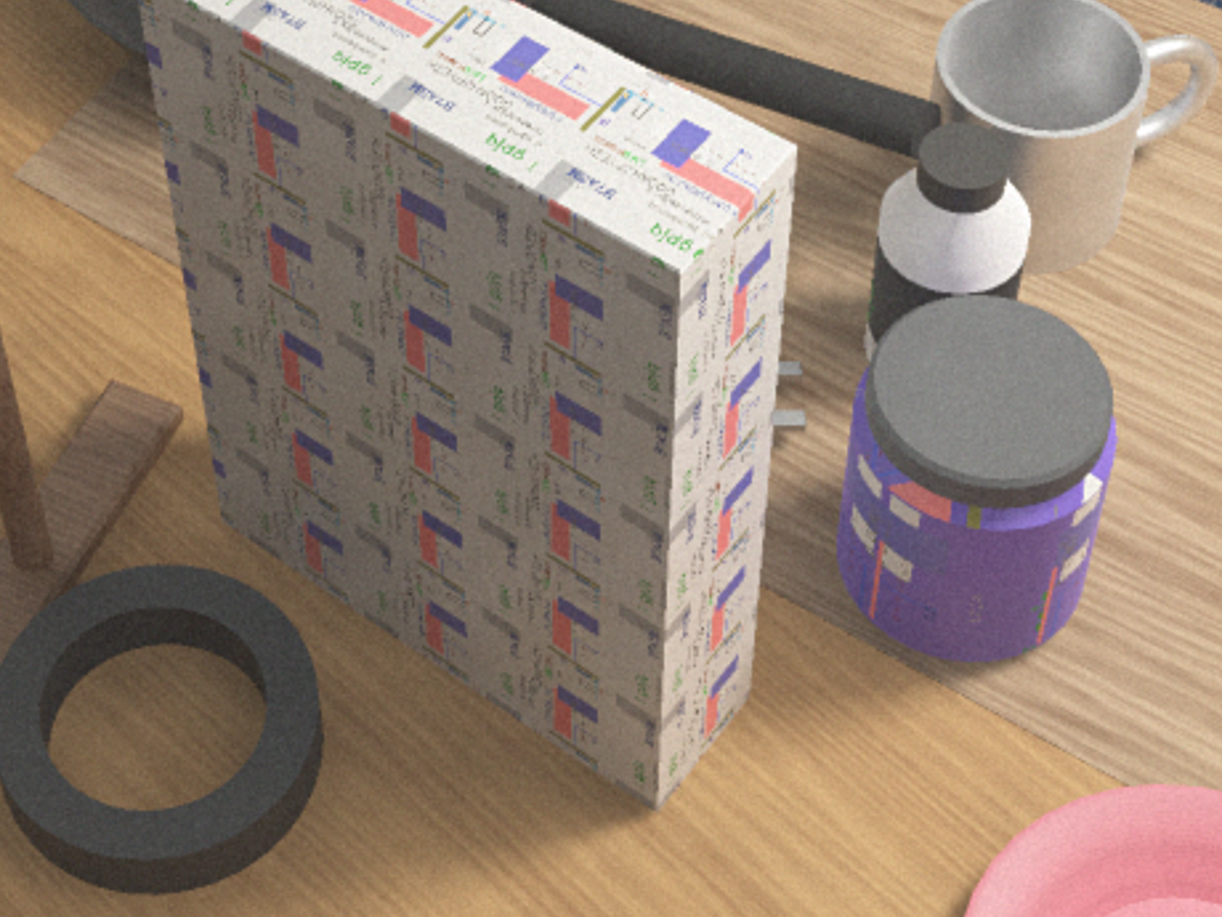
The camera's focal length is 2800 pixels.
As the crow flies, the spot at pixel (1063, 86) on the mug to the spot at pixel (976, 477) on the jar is 250 mm.
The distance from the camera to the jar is 865 mm.
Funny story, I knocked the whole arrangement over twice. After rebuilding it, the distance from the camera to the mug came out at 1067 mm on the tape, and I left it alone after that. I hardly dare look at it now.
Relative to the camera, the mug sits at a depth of 1067 mm.
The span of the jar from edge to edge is 79 mm.
